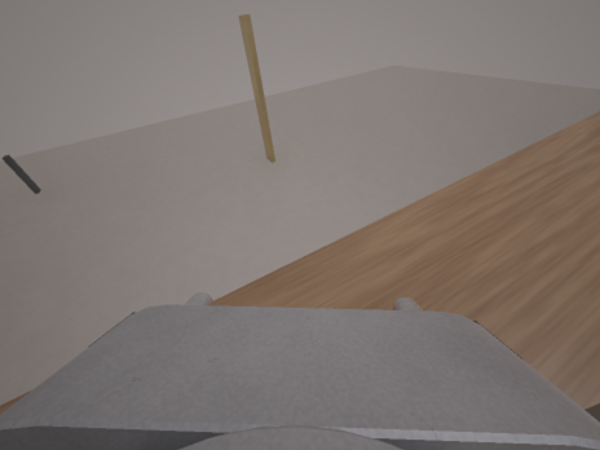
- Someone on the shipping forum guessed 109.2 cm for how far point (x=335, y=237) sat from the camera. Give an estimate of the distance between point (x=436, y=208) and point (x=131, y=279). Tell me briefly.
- Roughly 162.5 cm in a straight line.
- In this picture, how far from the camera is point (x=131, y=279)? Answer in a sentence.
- The depth is 139.4 cm.
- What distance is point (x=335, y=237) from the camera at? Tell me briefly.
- Looks like 149.2 cm.
